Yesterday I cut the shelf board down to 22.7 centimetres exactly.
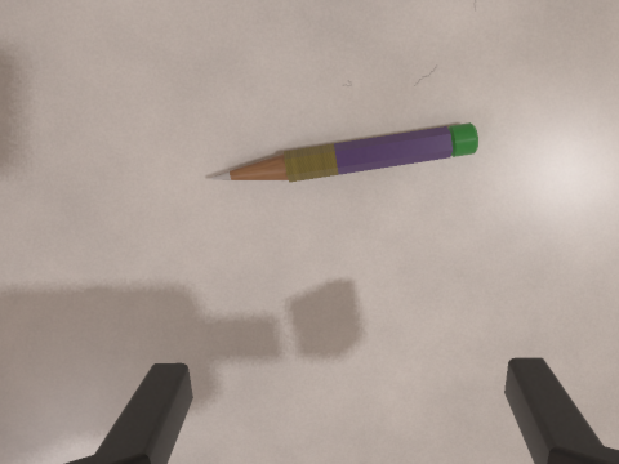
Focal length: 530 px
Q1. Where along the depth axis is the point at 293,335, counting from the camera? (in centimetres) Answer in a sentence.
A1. Its depth is about 18.8 centimetres.

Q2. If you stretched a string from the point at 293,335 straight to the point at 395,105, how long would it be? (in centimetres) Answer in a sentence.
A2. The distance is about 8.7 centimetres.

